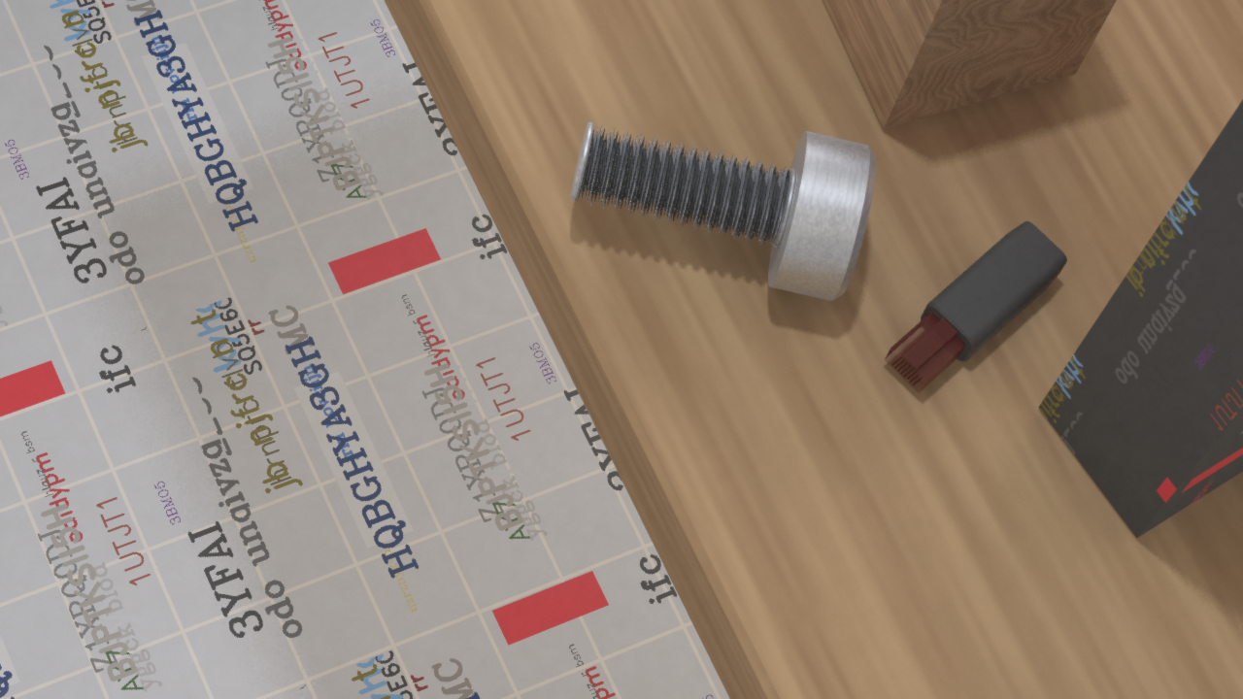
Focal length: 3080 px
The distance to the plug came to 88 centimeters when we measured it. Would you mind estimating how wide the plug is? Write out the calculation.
Distance = 88.0 cm (as stated)
Opposite edges: (952, 282), (997, 332)
Size in the image = sqrt((997 - 952)^2 + (332 - 282)^2) = 67 px
Physical size = distance * size in the image / focal length = 88.0 * 67 / 3080 = 1.9 cm
